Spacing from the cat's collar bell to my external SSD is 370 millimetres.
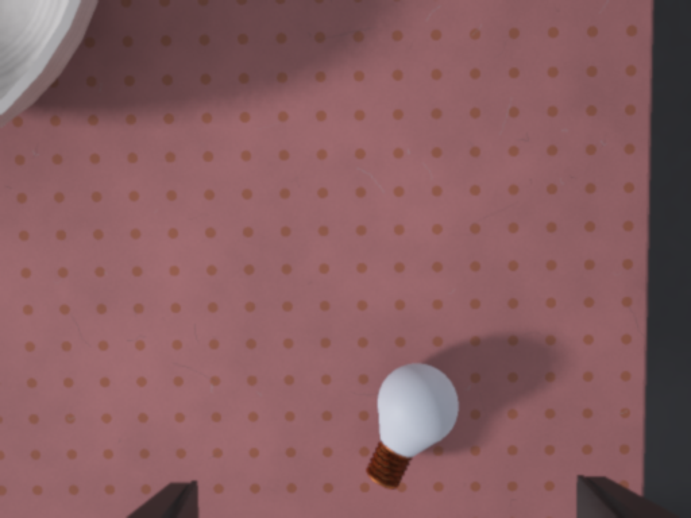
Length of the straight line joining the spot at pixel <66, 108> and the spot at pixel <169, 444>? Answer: 139 millimetres
